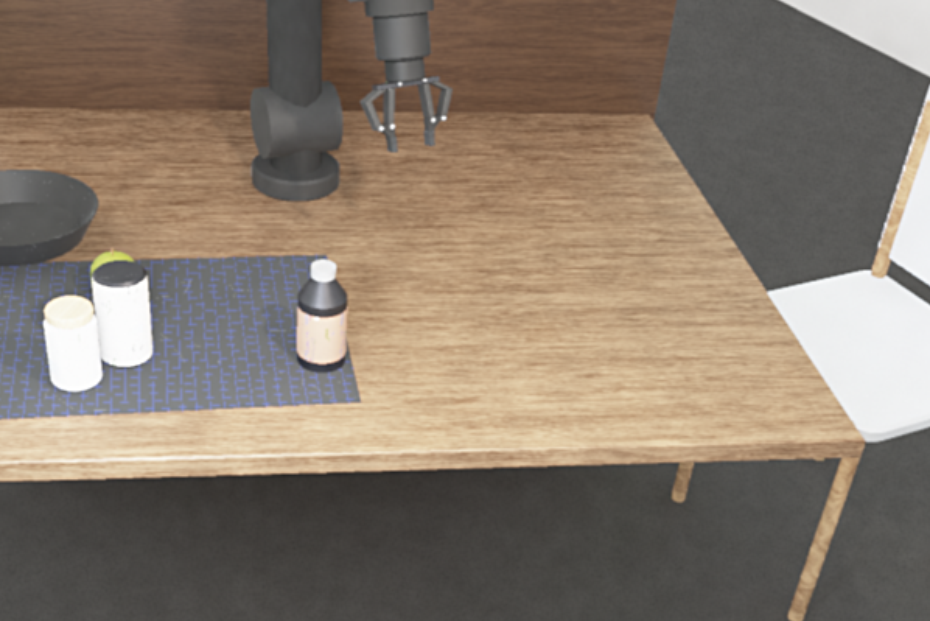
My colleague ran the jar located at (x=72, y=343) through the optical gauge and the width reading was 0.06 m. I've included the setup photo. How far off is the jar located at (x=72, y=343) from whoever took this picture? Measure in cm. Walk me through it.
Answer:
Actual span = 6.0 cm (from the question)
Edge pixels: (47, 346), (96, 340)
Apparent span = √((96 - 47)² + (346 - 340)²) = 49 px
Focal length ≈ 1270 px
Distance = focal length × actual span / apparent span = 1270 × 6.0 / 49 = 155.5 cm
